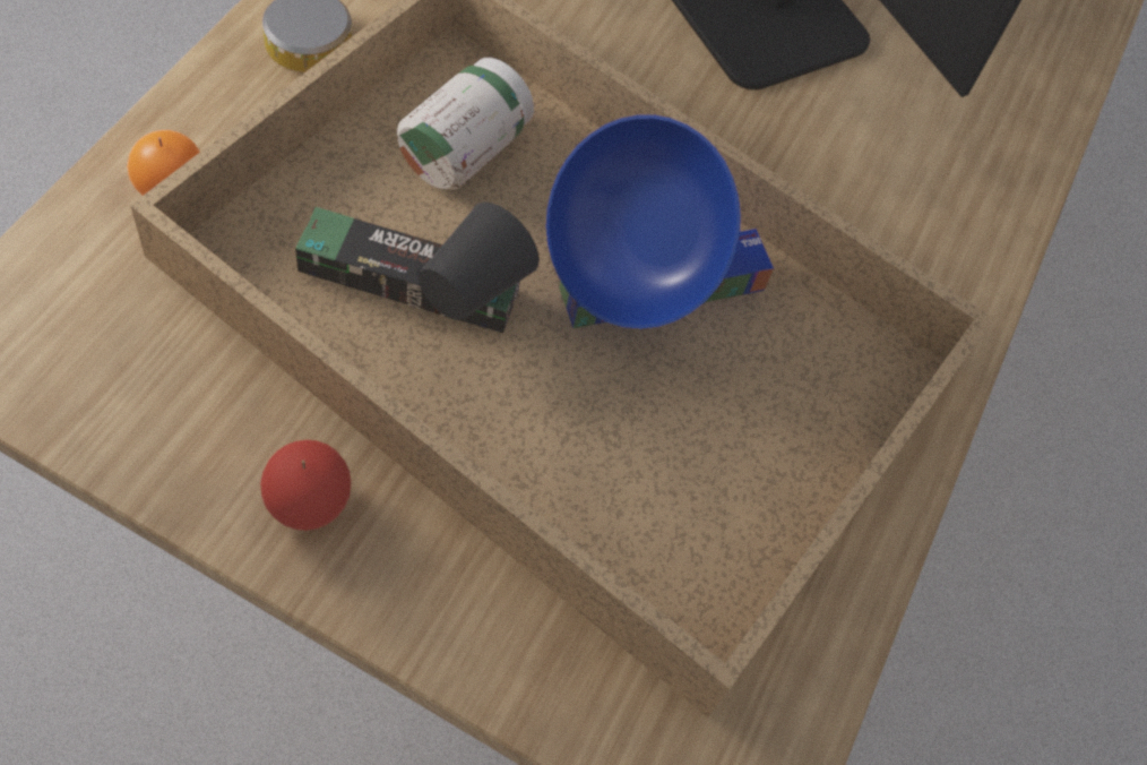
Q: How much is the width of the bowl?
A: 167 millimeters
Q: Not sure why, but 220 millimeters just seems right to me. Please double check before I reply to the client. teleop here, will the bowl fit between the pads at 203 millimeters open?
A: yep
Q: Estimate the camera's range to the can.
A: 1238 millimeters
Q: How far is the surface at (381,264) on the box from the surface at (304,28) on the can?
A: 283 millimeters
